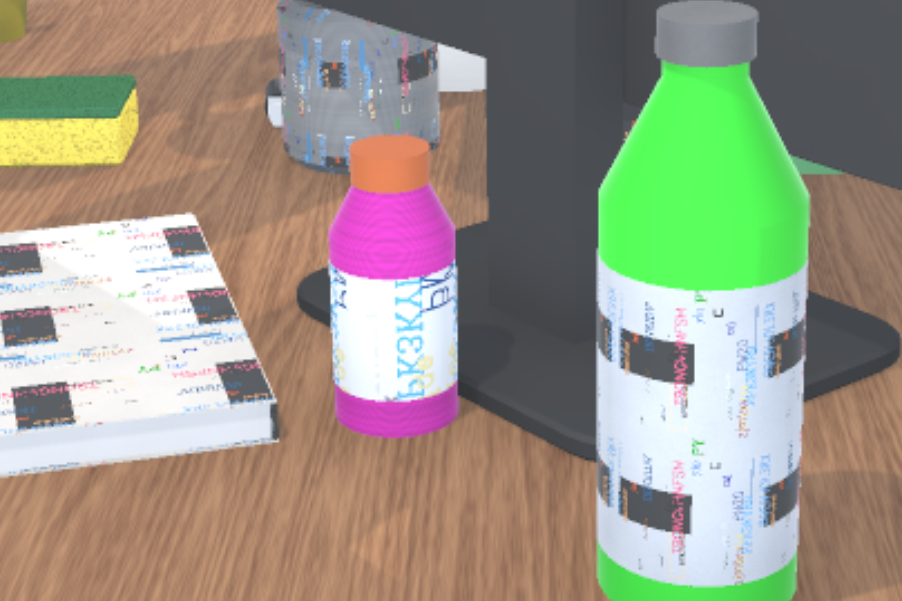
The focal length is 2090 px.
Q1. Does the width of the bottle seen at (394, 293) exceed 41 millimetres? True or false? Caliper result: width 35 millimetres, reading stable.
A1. false

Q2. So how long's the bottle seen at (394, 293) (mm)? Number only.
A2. 87

